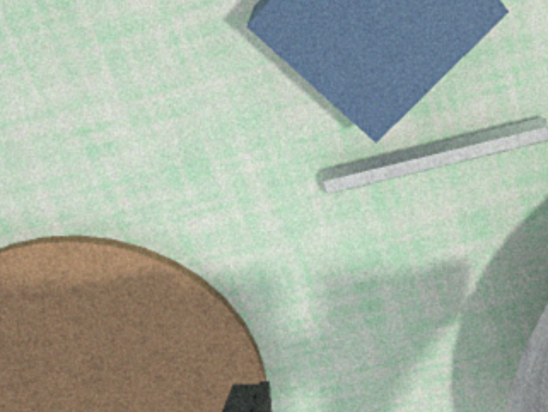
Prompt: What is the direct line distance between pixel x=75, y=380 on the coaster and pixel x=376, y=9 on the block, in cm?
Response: Approximately 13.5 cm.

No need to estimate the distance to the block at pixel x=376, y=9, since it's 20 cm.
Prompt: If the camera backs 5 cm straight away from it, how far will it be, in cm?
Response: 25 cm.

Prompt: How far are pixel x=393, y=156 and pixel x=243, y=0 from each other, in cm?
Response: Approximately 5.1 cm.

